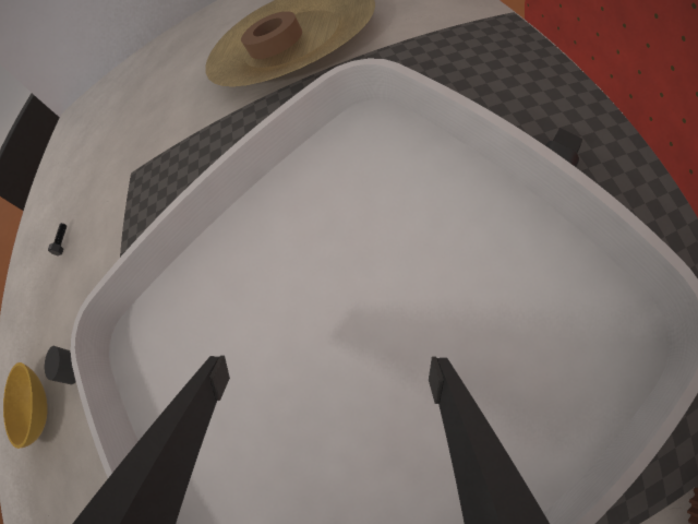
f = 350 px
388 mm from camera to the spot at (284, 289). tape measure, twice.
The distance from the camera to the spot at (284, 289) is 388 mm.
